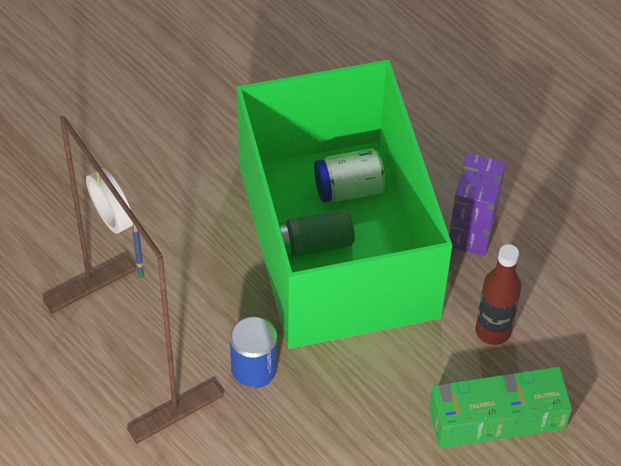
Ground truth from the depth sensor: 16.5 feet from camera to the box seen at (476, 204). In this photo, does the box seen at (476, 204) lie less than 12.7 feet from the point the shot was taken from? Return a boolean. false
